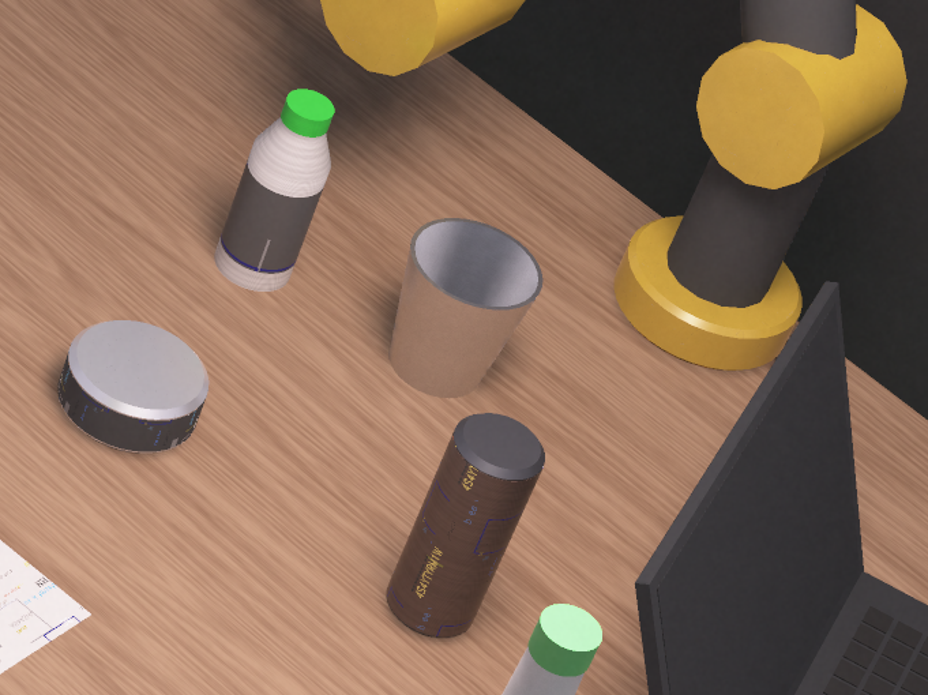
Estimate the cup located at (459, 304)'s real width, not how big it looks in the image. 7 cm
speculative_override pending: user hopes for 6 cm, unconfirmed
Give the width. 7 cm
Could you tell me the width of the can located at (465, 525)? 5 cm
